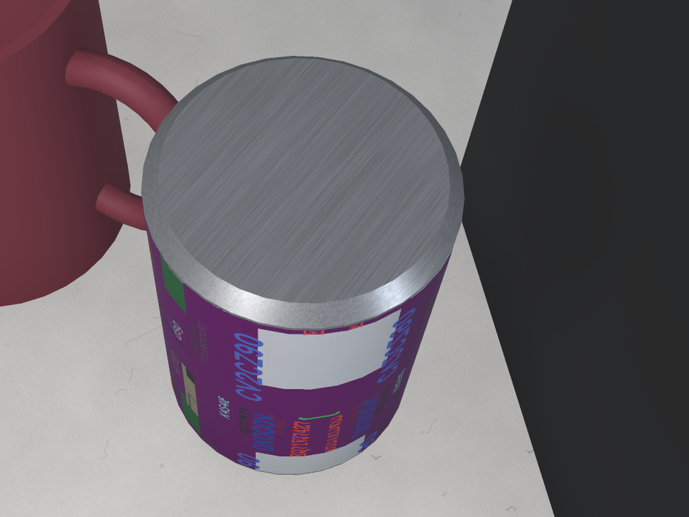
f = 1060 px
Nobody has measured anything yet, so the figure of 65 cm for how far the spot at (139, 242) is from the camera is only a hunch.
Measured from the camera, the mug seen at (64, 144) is 28.9 cm away.
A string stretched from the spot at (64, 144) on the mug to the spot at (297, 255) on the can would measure 9.4 cm.
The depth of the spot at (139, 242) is 35.3 cm.
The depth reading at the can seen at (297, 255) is 23 cm.
